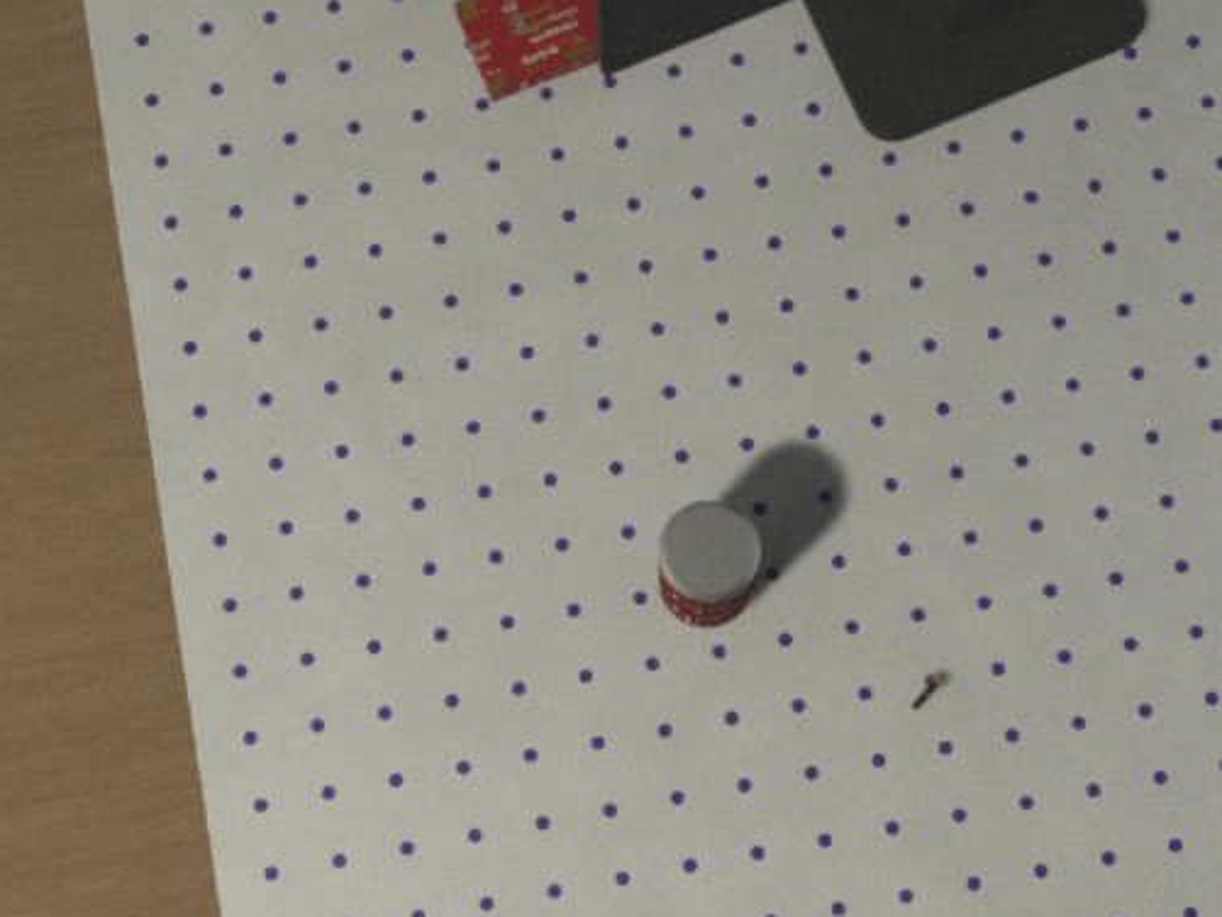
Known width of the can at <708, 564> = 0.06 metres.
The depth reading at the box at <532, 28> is 1.89 metres.
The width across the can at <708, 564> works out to 0.06 metres.
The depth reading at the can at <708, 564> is 1.72 metres.
